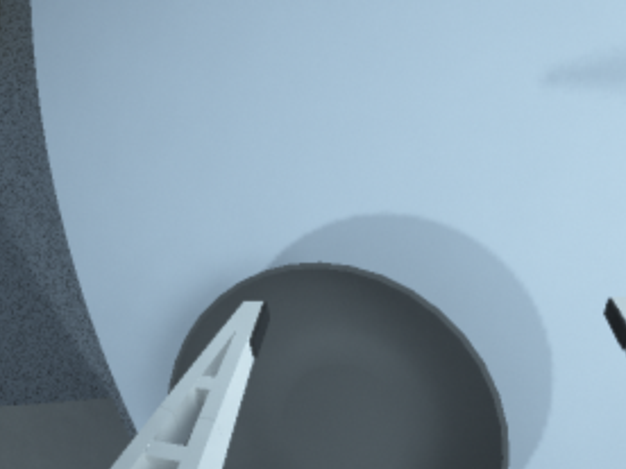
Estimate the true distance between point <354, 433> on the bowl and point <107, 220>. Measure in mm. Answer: 245
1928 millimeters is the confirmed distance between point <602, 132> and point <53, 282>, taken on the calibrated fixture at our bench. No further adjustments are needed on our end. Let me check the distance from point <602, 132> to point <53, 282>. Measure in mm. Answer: 1928
